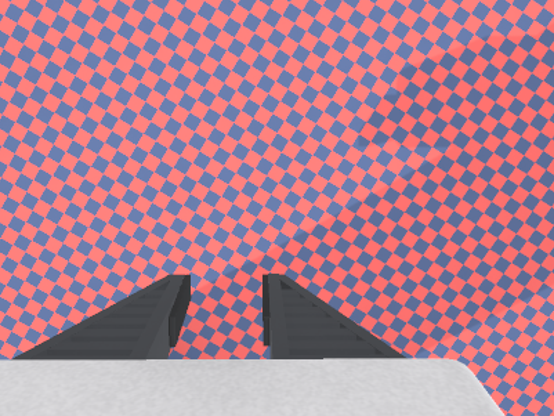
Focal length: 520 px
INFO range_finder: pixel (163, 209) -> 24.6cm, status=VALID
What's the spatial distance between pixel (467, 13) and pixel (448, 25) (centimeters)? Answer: 1cm.
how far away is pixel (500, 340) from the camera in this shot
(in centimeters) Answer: 27cm.
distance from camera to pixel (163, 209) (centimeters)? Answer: 24.6cm.
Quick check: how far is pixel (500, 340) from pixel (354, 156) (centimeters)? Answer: 12.1cm.
